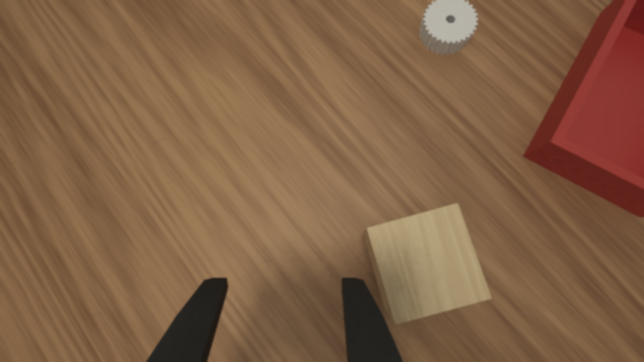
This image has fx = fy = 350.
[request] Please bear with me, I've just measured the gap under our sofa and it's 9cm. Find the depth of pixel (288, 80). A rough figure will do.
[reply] 26cm
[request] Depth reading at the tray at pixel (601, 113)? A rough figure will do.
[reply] 24cm
